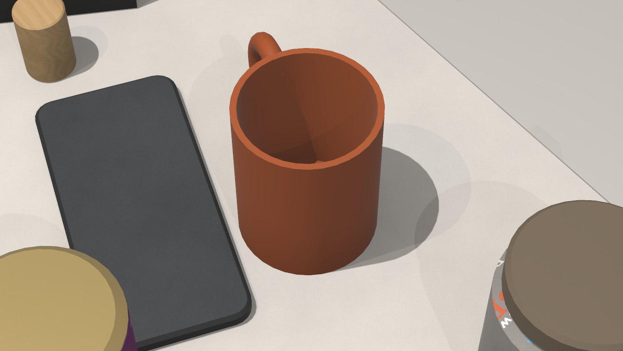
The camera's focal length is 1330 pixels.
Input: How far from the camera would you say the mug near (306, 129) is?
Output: around 638 millimetres
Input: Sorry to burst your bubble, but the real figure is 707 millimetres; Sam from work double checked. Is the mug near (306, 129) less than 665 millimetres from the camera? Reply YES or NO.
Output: NO
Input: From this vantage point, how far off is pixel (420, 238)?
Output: around 705 millimetres
